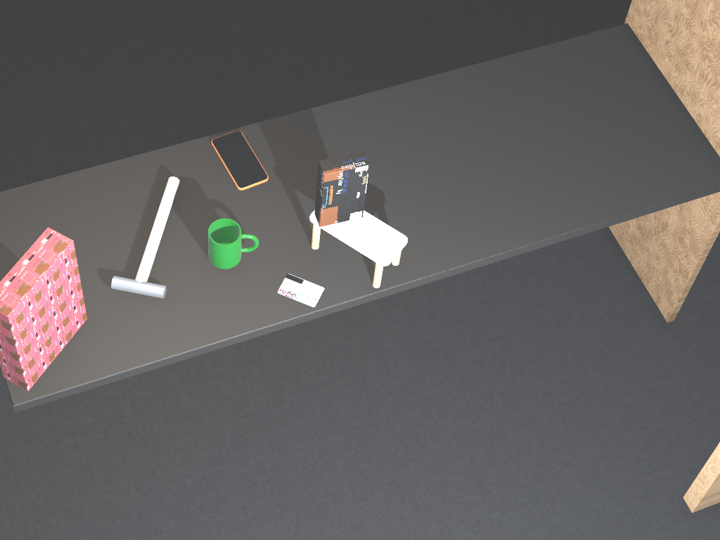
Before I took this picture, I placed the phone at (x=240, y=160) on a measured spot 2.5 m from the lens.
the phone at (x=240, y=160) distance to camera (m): 2.5
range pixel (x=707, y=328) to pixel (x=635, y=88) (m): 0.62
